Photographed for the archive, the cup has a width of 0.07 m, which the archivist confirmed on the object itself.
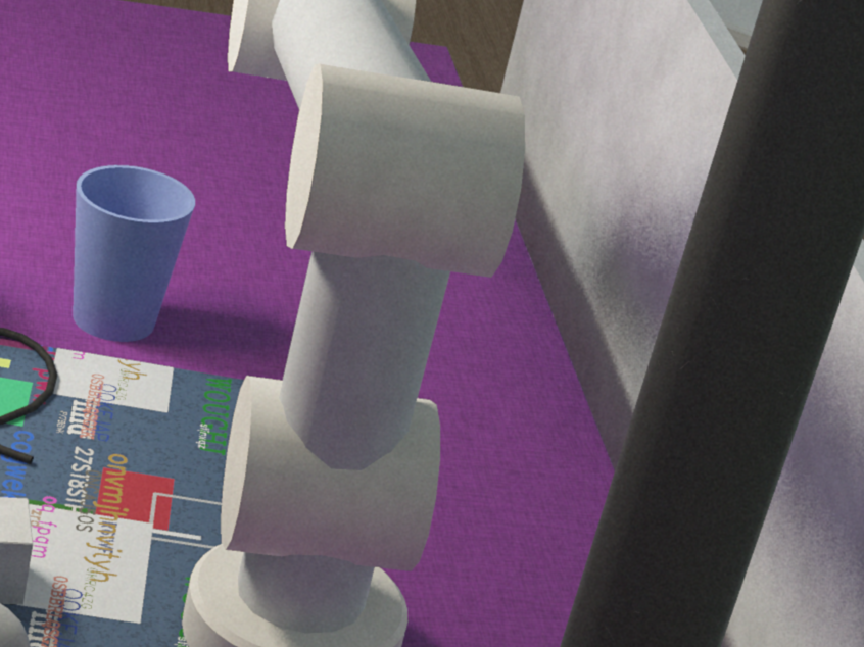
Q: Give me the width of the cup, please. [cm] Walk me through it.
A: Actual span = 7.0 cm, as given
No estimate is needed, so the answer is 7.0 cm.
